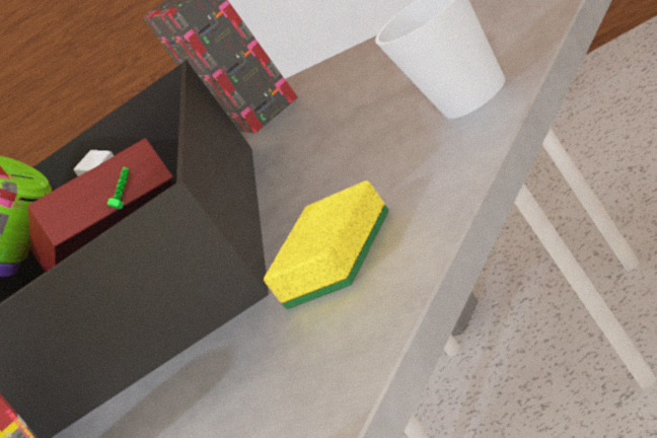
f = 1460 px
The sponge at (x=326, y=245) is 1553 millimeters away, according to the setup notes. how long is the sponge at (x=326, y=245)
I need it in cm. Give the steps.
Distance from the camera ≈ 155.3 cm (your figure)
Edges: (292, 307), (365, 181)
Span in the image = √((365 − 292)² + (307 − 181)²) = 146 px
Real span = distance from the camera × span in the image / focal length = 155.3 × 146 / 1460 = 15.5 cm
